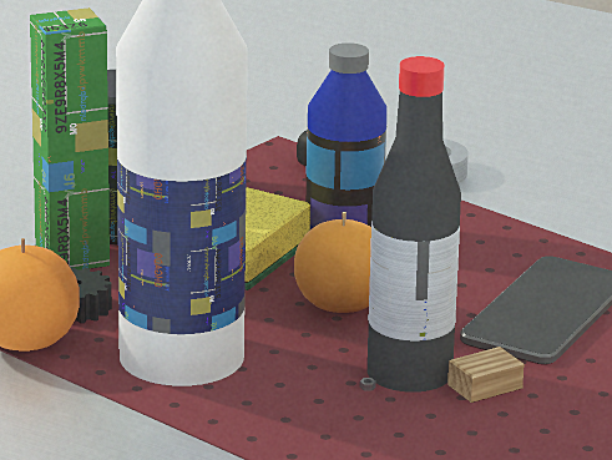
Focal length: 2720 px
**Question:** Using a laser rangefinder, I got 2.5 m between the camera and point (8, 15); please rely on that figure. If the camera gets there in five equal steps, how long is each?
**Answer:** 0.5 m

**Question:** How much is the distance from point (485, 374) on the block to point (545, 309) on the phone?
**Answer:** 0.13 m

